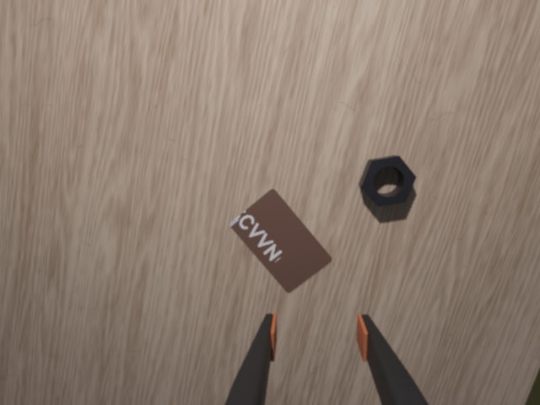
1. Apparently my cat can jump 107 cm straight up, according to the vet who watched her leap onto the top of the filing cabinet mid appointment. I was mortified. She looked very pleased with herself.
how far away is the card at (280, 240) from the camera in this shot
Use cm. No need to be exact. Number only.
31
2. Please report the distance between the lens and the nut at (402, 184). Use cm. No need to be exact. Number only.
27
